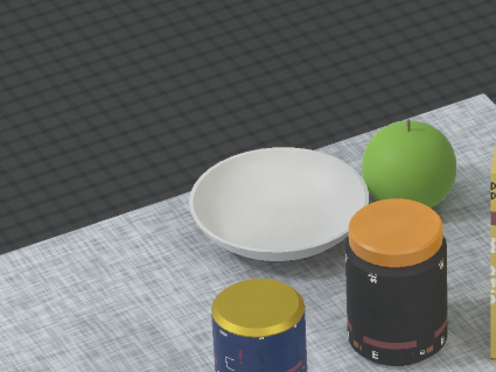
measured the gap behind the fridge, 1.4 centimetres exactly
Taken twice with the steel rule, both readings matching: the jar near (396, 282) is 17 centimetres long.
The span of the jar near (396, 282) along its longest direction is 17 centimetres.
